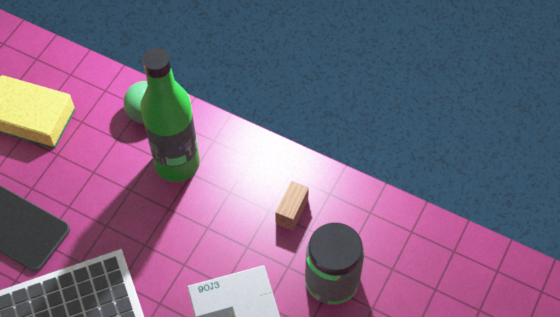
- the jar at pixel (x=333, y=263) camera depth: 1069 mm.
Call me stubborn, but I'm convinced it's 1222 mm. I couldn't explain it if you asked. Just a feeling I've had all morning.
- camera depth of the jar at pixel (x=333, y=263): 1069 mm.
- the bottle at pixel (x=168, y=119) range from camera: 1112 mm.
